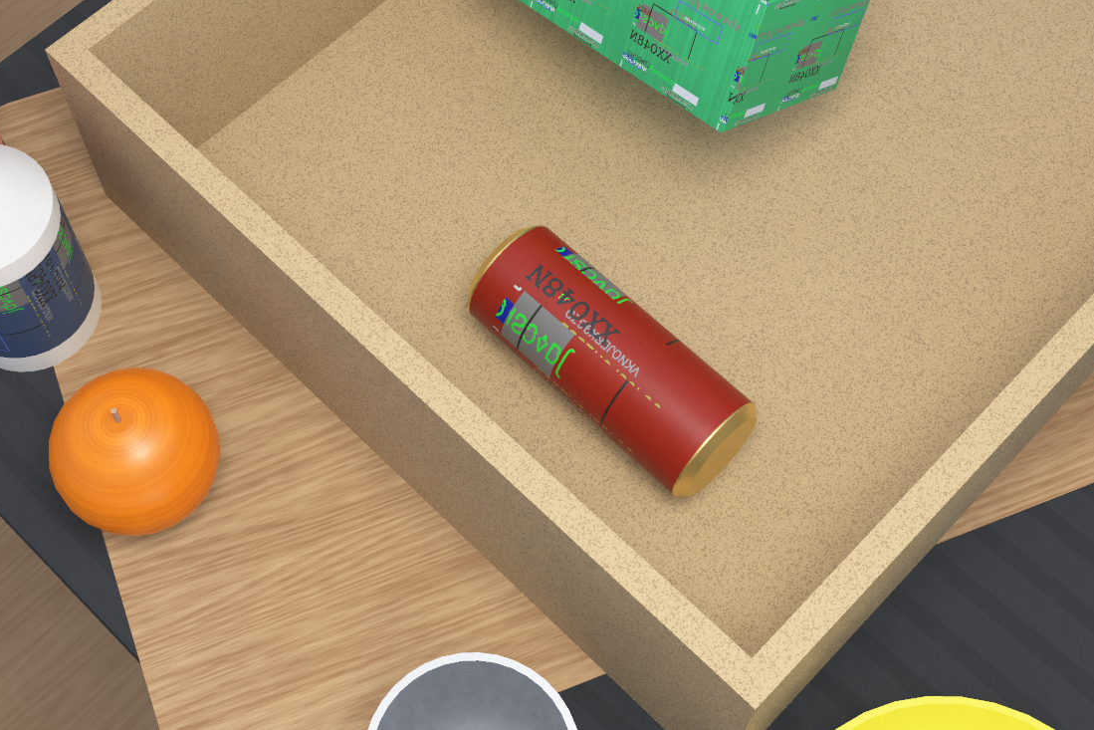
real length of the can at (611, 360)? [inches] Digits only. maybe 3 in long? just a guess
5
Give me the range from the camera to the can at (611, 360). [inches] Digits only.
28
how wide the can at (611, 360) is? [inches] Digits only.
2
